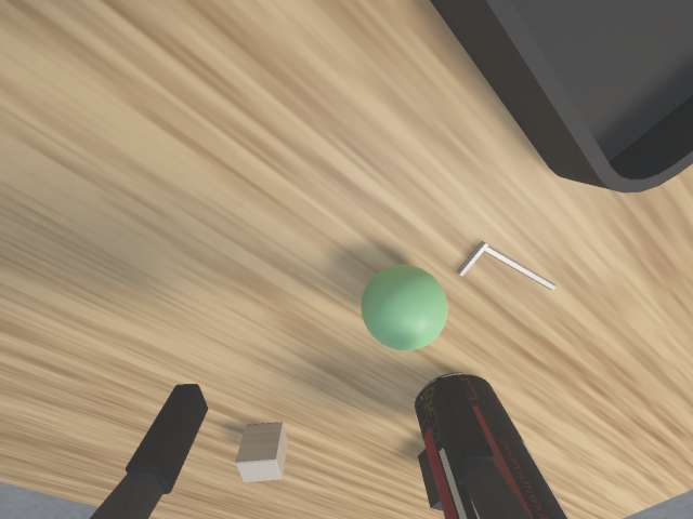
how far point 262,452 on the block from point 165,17 About 226 mm
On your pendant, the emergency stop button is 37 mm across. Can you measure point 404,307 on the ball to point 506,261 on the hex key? About 67 mm
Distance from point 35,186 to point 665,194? About 287 mm
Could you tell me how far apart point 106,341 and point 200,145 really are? About 130 mm
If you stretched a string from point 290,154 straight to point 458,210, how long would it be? About 81 mm
